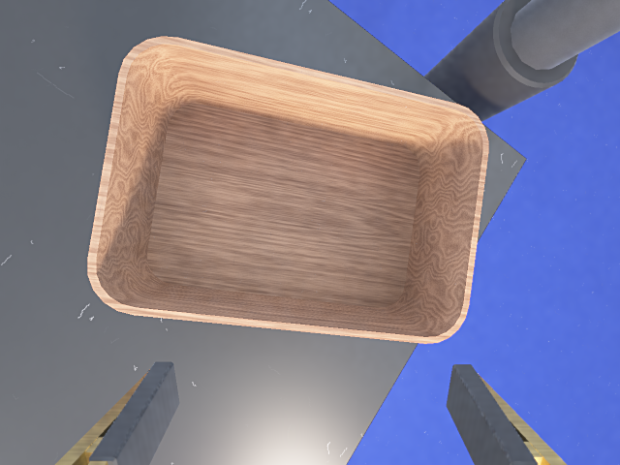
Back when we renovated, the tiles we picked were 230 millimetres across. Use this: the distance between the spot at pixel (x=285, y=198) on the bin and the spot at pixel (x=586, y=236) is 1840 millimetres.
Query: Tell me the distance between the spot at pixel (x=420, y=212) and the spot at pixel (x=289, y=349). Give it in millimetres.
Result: 213 millimetres
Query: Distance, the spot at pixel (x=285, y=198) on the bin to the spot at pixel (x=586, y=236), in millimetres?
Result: 1840 millimetres
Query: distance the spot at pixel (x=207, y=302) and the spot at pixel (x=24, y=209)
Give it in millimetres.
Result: 213 millimetres
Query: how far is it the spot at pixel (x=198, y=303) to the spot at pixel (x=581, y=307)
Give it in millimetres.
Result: 1943 millimetres
